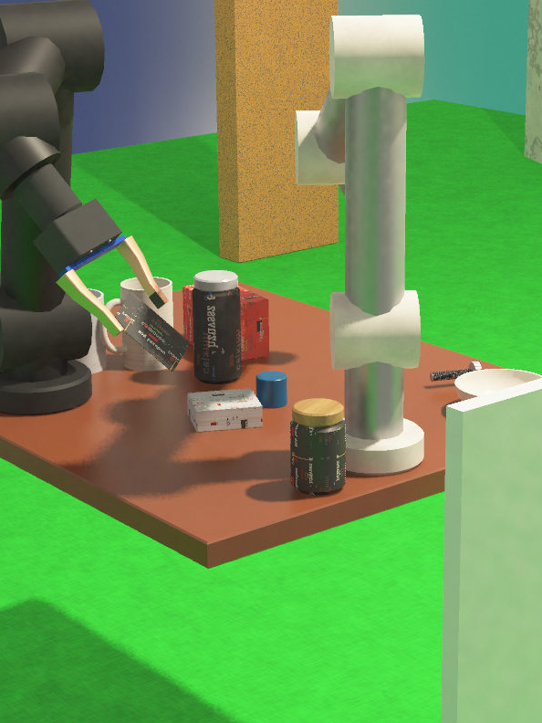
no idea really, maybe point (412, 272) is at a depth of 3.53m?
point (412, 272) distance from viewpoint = 5.31m
